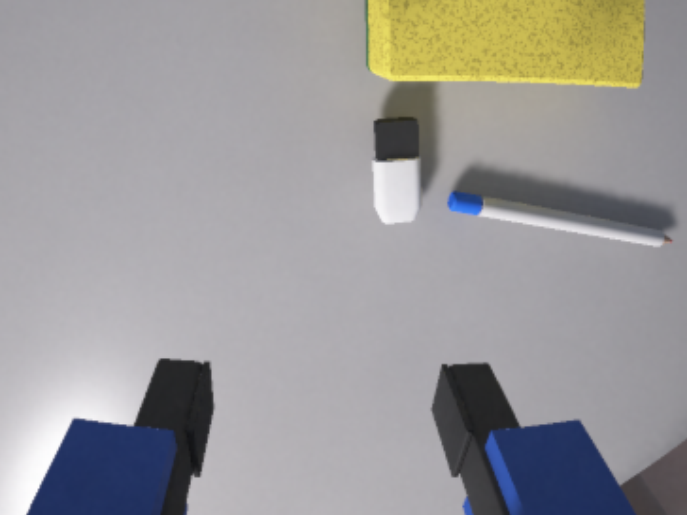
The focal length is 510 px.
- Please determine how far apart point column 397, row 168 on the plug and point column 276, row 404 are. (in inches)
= 5.6
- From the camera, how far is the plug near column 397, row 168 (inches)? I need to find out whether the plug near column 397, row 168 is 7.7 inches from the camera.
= 8
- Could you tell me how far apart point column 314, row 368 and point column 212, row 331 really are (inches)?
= 2.2
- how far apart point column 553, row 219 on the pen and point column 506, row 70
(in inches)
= 3.5
